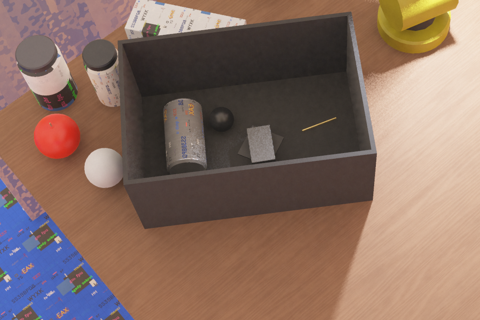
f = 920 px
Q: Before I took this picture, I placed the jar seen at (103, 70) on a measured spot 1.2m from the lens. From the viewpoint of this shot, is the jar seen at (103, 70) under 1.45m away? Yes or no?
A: yes
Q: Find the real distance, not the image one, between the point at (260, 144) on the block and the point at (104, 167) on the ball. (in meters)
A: ~0.2m
